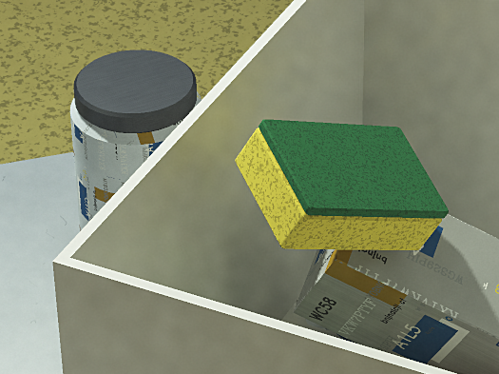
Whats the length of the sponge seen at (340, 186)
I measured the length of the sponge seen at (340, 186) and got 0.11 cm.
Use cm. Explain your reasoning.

0.11 cm can't be right, so I'll go by the picture.
Distance from the camera ≈ 123.8 cm
Endpoints: (247, 183), (433, 186)
Size in the image = √((433 - 247)² + (186 - 183)²) = 186 px
Focal length ≈ 2250 px
Physical size = distance from the camera · size in the image / focal length = 123.8 · 186 / 2250 = 10.2 cm
